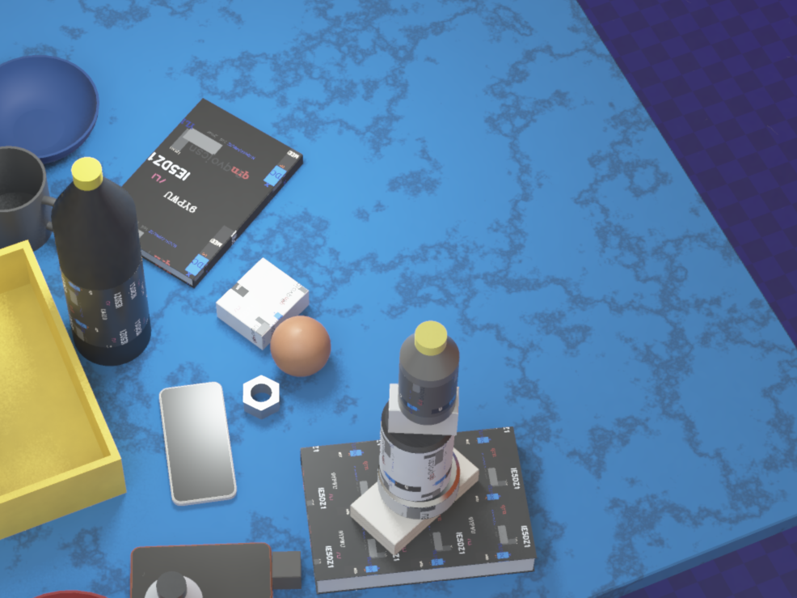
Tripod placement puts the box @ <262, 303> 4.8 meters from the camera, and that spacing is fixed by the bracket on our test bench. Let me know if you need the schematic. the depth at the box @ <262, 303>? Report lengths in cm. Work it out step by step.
Depth = 480.0 cm, as given
No estimate is needed, so the answer is 480.0 cm.
